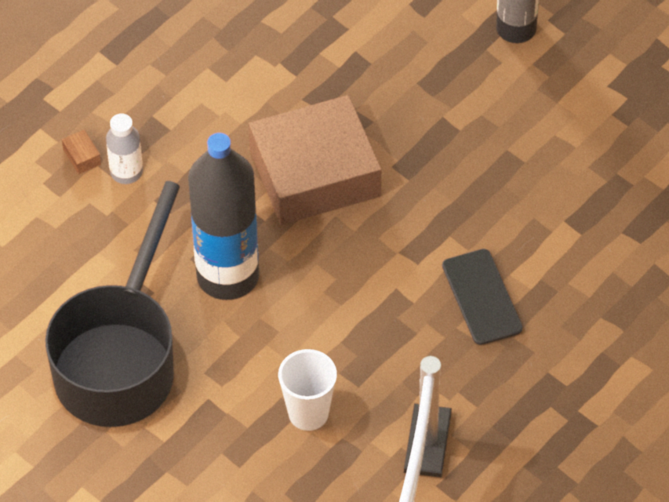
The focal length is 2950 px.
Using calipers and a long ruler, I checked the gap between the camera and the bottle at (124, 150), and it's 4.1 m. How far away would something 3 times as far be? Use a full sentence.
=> That comes to 12.3 m.
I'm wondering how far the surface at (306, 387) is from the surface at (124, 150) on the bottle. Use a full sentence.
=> Taking depth into account, the surface at (124, 150) on the bottle and the surface at (306, 387) are 0.44 m apart.
